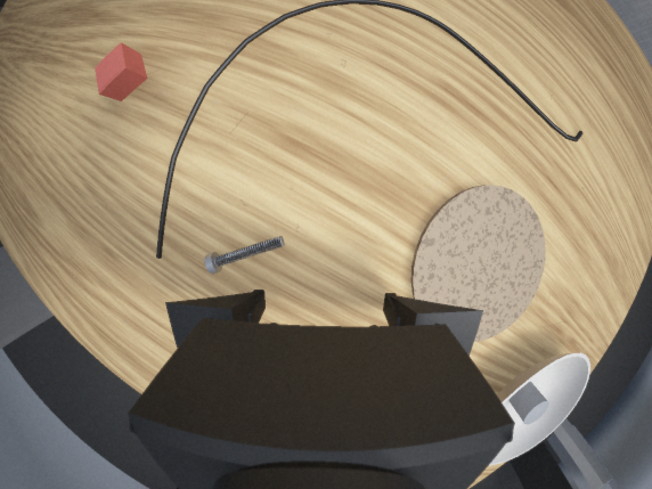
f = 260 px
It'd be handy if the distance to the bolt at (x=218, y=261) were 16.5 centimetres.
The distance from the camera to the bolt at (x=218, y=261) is 12.9 centimetres.
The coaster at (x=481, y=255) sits 12.9 centimetres from the camera.
